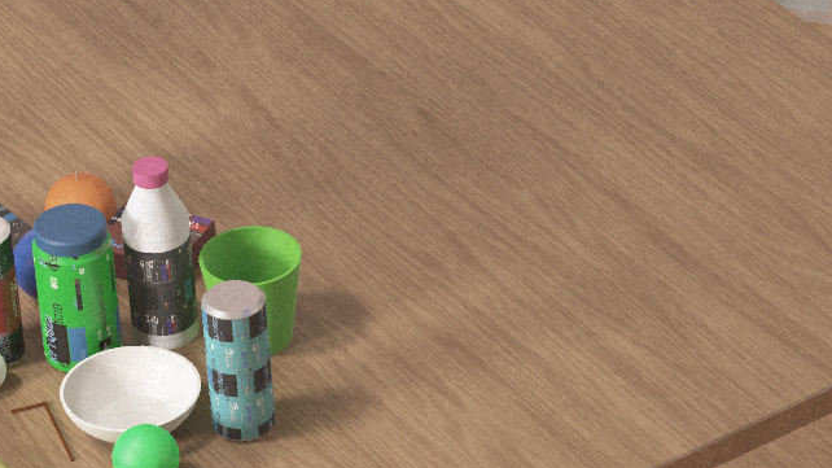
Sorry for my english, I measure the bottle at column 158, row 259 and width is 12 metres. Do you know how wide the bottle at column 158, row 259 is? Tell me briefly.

That 12 metres doesn't fit this picture. I'd estimate 0.06 metres.

